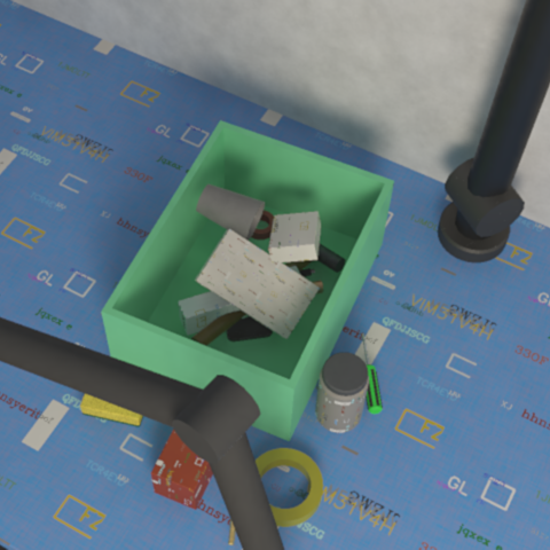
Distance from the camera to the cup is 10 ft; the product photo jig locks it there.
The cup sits 10 ft from the camera.
